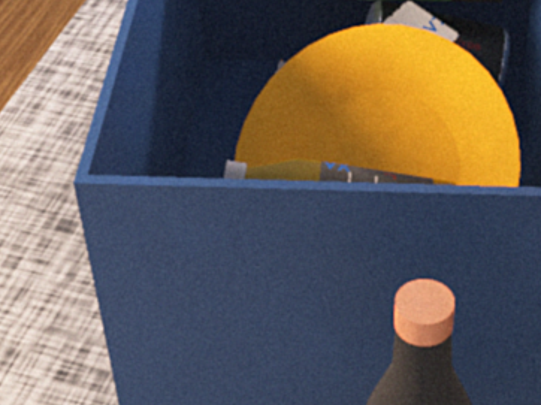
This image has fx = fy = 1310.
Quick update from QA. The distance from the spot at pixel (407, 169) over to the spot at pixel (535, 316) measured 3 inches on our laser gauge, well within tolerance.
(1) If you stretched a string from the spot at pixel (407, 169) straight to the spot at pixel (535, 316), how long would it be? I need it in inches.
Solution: 3 inches.
